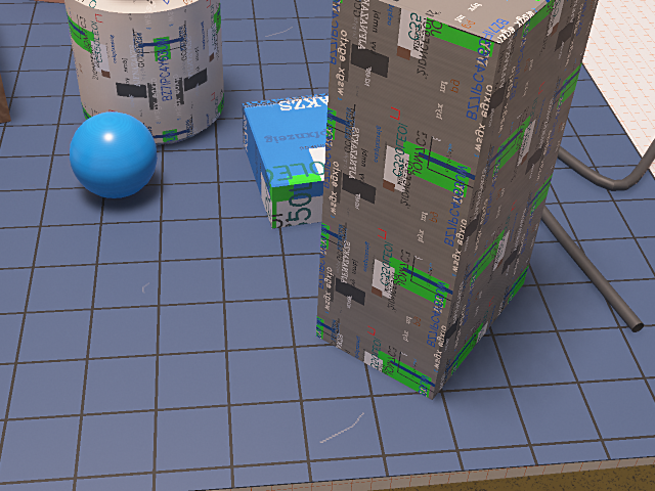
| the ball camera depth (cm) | 42.9 |
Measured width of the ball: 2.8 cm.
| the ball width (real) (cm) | 2.8 |
